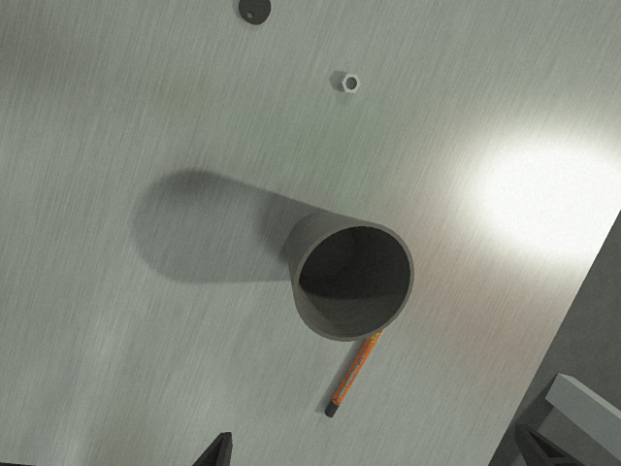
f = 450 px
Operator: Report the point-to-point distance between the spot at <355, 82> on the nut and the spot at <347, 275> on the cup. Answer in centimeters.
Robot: 14.8
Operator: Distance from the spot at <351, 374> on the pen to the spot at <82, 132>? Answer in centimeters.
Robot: 28.6
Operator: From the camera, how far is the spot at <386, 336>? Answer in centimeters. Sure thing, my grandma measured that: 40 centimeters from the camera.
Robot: 40
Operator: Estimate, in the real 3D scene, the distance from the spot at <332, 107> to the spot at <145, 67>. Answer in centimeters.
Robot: 13
